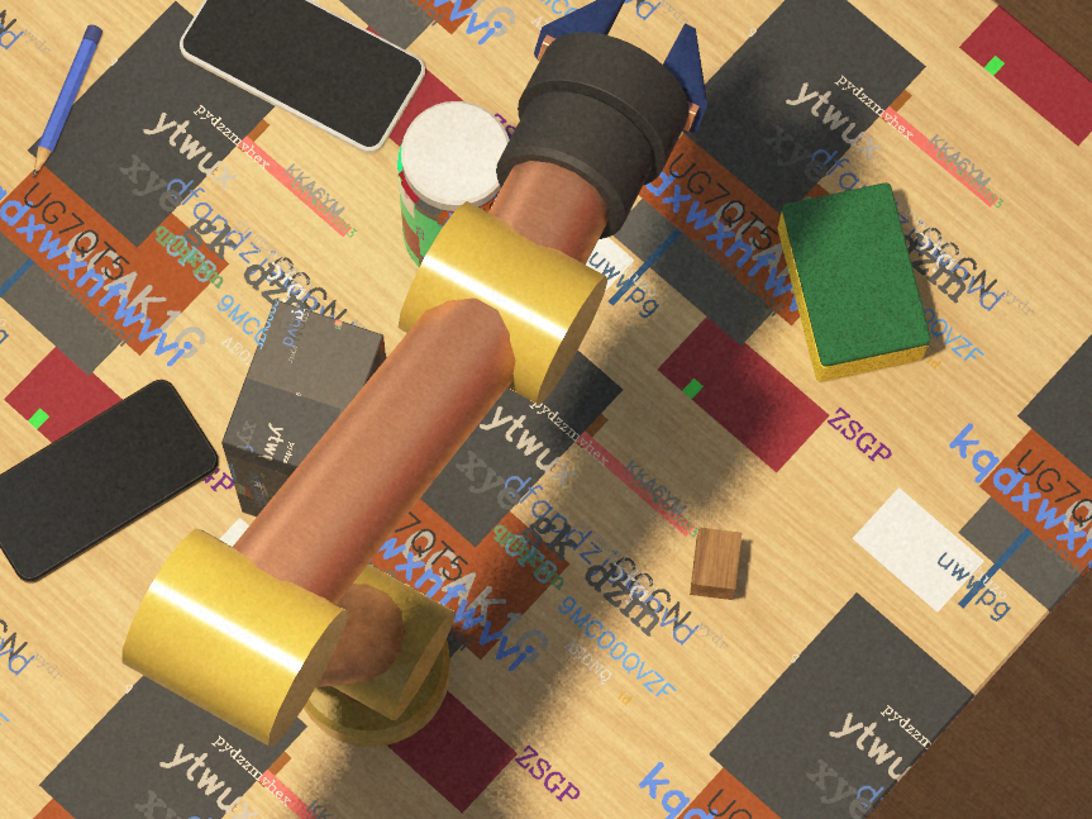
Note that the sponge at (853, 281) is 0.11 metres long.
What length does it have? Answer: 0.11 metres.
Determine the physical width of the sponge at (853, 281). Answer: 0.07 metres wide.
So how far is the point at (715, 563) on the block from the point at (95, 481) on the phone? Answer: I get 0.38 metres.
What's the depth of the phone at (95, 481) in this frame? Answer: 2.04 metres from the camera.
